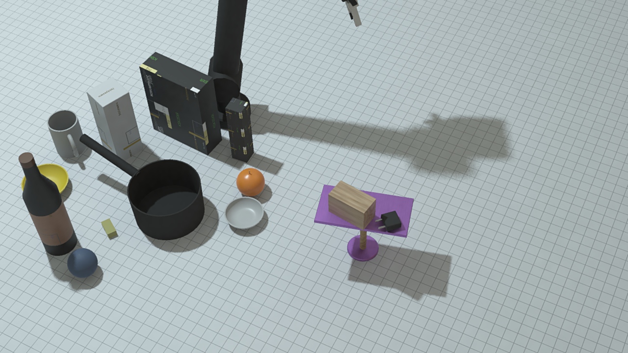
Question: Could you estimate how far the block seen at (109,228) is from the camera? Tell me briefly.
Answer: 2.05 metres.

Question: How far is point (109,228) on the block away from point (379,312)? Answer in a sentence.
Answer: I'd say 0.66 metres.

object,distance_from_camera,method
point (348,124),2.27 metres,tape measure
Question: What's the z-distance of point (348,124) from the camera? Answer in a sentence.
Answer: The answer is 2.27 metres.

